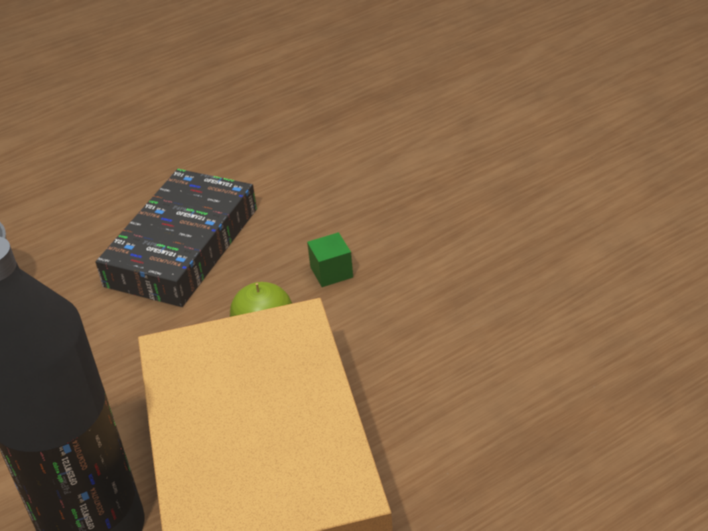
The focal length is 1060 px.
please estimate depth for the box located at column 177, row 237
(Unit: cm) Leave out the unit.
113.4

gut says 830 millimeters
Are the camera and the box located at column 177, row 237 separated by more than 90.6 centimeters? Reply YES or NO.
YES

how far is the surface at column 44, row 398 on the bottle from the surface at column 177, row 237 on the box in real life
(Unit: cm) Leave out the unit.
41.5

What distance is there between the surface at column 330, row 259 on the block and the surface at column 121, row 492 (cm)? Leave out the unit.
35.2

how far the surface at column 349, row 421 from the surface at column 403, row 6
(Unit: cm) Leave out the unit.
87.6

